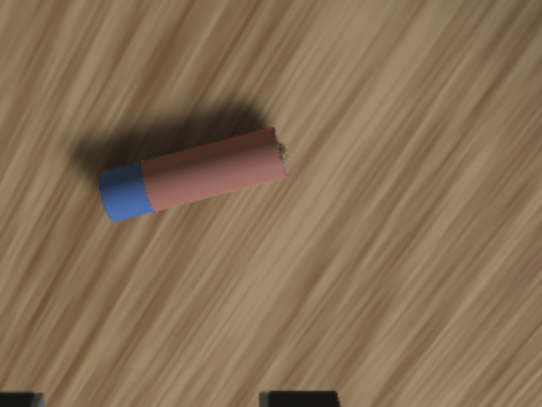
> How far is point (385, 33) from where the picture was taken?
0.214 m
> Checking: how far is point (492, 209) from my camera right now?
0.238 m
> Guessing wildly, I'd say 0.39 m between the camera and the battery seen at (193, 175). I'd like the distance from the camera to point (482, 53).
0.218 m
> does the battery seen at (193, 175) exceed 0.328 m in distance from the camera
No
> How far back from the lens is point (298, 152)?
0.228 m
